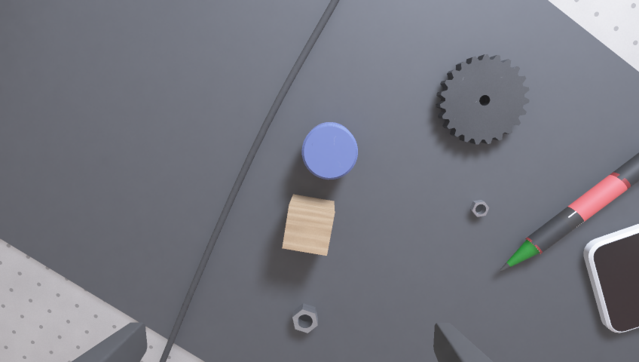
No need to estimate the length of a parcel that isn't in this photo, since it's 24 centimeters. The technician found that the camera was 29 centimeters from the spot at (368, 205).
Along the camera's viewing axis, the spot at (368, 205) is 29 centimeters out.
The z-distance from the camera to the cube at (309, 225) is 26.1 centimeters.
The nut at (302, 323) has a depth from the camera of 30.6 centimeters.
